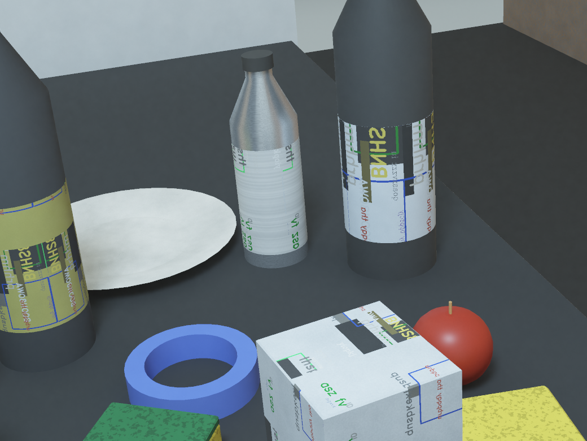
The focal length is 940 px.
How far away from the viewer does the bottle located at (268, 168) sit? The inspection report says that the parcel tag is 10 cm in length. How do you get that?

Physical size ≈ 21.7 cm
Opposite edges: (256, 49), (278, 267)
Apparent size = sqrt((278 - 256)^2 + (267 - 49)^2) = 219 px
Distance from the camera = focal length * physical size / apparent size = 940 * 21.7 / 219 = 93.1 cm
